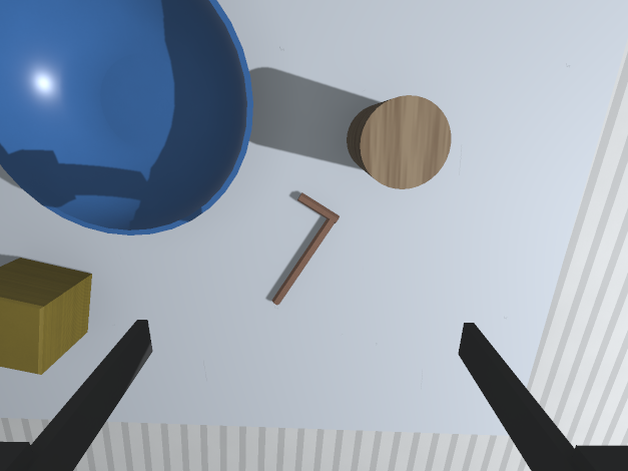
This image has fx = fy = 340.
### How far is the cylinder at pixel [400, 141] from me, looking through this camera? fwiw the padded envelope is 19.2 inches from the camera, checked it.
~6.3 inches.

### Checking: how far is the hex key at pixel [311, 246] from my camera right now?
~9.2 inches.

